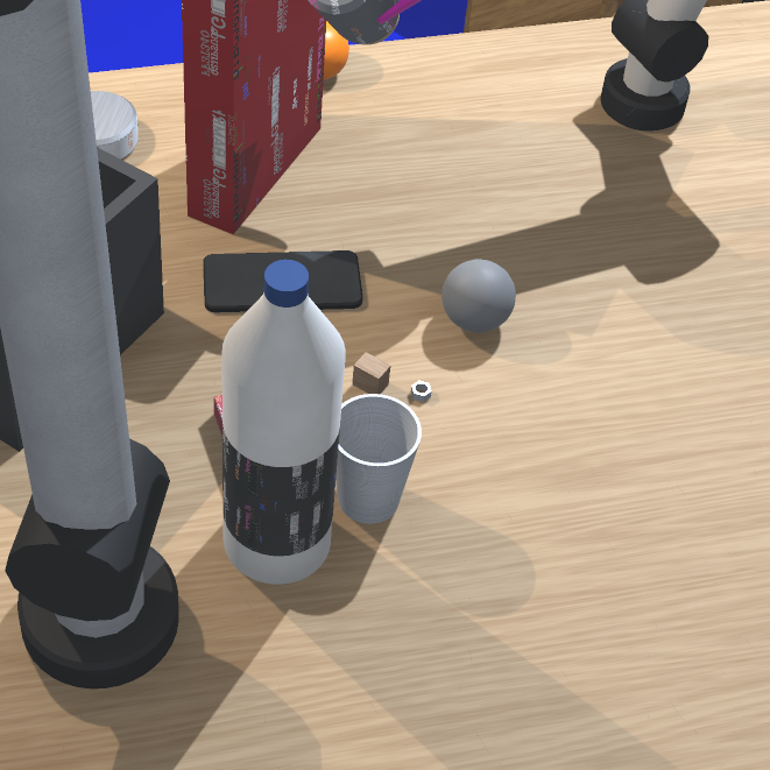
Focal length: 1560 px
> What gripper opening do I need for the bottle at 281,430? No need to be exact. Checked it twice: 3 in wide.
The stated value is 3 in.
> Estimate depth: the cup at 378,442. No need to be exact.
The depth is 46 in.
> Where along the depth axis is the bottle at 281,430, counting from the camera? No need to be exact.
Depth: 39 in.
